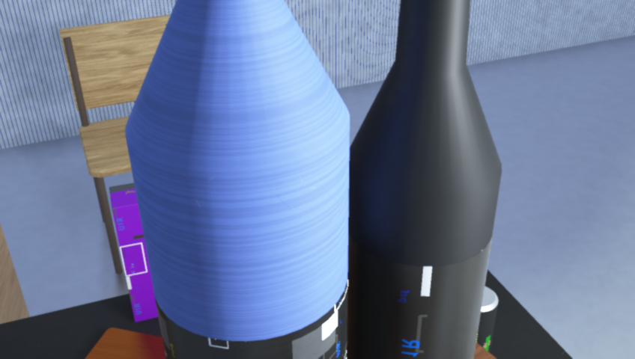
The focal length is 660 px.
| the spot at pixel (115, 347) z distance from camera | 37.4 in |
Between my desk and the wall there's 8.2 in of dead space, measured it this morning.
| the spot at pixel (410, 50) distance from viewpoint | 11.2 in |
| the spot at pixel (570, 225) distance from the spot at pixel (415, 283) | 105 in |
